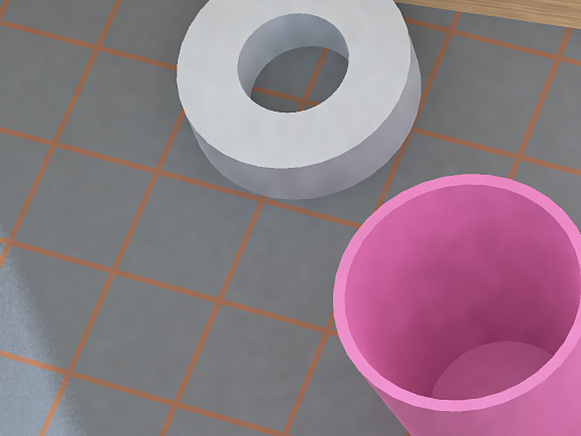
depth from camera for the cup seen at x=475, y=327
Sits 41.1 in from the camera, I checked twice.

41.1 in.

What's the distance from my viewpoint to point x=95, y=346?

42.5 in.

